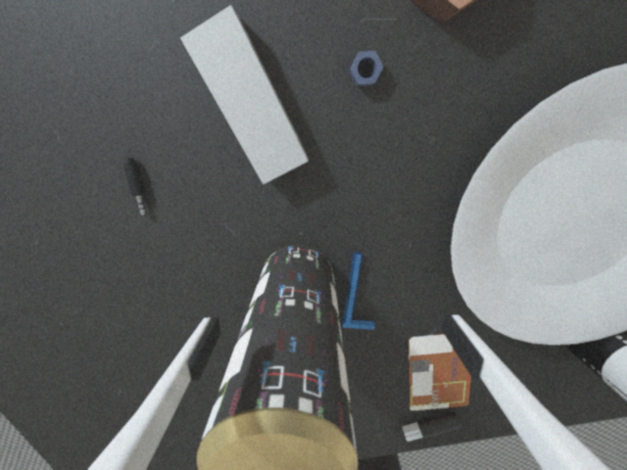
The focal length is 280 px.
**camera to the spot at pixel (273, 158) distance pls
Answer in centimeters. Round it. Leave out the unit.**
17

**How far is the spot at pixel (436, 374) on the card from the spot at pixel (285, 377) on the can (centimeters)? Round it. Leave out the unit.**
21

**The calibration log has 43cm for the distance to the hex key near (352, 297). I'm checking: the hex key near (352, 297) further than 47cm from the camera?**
No

